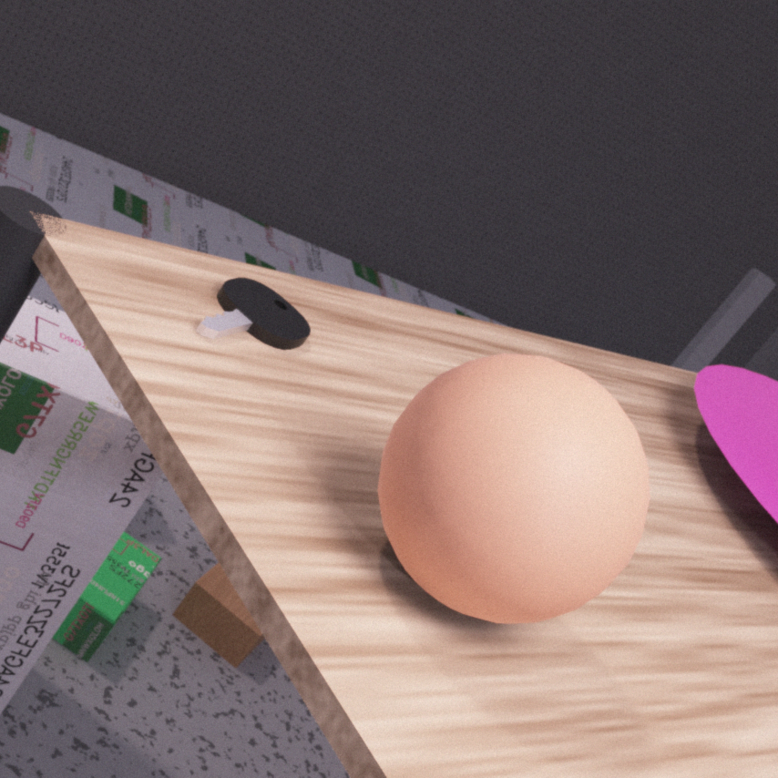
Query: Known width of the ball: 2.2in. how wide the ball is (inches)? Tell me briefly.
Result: The width across the ball works out to 2.2in.
